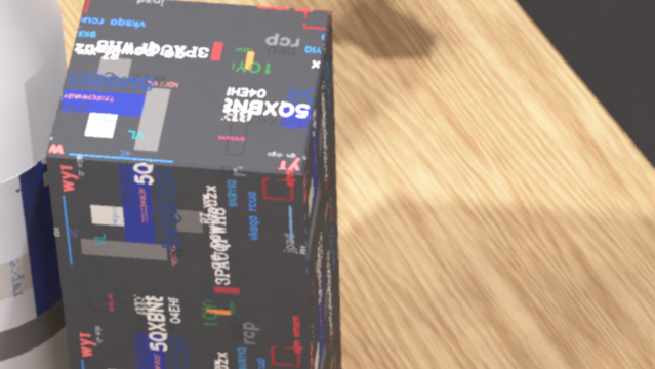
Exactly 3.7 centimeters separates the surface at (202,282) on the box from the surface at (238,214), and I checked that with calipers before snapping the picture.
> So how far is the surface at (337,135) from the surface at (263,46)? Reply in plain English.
Measured point to point, the surface at (337,135) and the surface at (263,46) are 27.8 centimeters apart.
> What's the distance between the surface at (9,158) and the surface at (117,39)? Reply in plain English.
Between the surface at (9,158) and the surface at (117,39), the distance is 5.9 centimeters.
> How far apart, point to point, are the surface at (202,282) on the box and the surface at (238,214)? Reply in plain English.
Measured point to point, the surface at (202,282) on the box and the surface at (238,214) are 3.7 centimeters apart.
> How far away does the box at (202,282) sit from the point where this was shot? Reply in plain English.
The box at (202,282) sits 114.1 centimeters from the camera.
